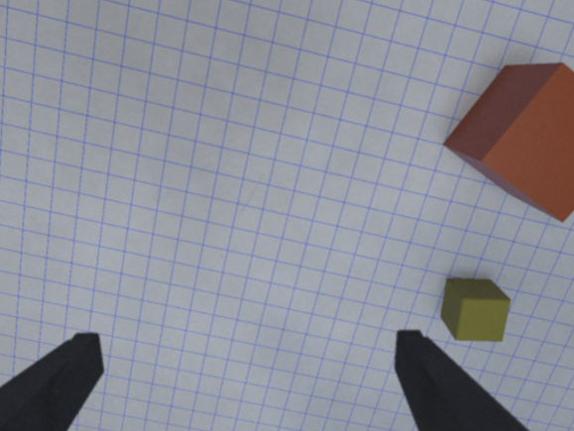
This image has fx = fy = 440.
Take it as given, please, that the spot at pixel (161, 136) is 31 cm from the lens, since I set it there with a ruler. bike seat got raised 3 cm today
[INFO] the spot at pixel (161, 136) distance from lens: 31 cm
